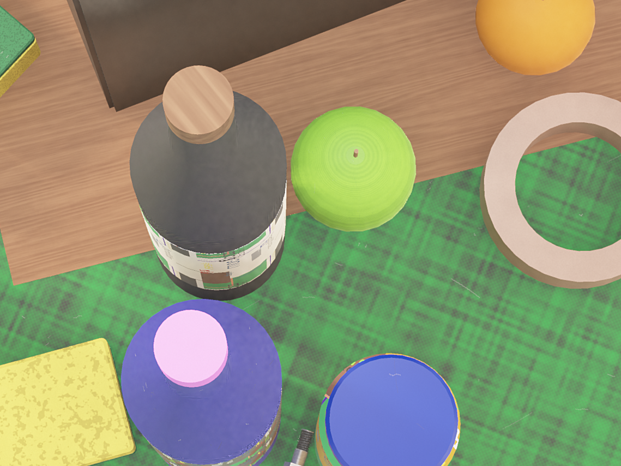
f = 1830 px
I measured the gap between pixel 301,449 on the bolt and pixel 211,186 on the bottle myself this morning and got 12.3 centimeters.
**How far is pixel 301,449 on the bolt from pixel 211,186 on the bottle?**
No need to estimate: it's 12.3 centimeters.

